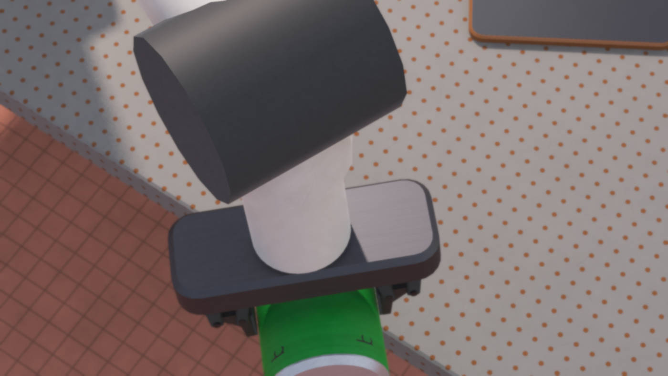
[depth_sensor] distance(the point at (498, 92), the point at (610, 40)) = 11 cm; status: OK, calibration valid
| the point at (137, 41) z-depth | 108 cm |
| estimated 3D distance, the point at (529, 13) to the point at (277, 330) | 43 cm |
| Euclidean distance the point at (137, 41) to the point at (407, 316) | 45 cm |
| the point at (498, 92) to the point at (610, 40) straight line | 11 cm |
